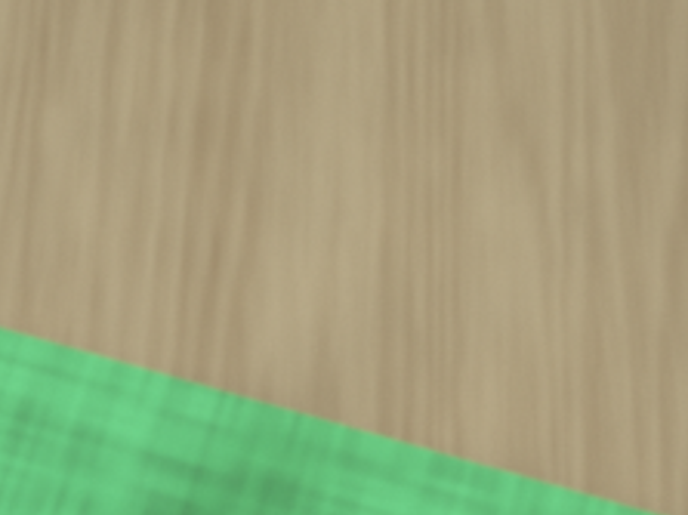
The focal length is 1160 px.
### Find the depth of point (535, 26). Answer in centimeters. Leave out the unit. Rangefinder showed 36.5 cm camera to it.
36.5

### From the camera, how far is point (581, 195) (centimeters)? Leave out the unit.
34.7

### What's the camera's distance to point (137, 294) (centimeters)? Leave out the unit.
34.6

